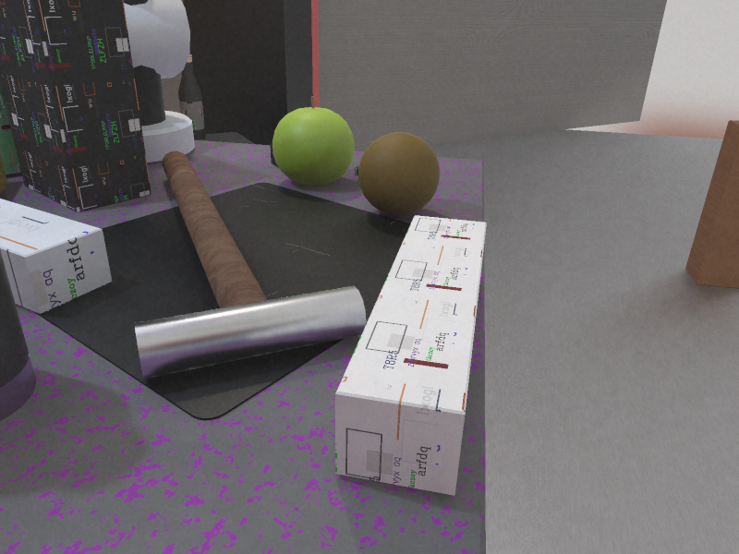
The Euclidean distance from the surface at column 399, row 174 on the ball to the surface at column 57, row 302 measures 24.8 centimetres.
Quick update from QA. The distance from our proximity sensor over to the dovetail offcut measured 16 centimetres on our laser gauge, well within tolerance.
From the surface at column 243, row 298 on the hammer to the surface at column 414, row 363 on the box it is 11.1 centimetres.
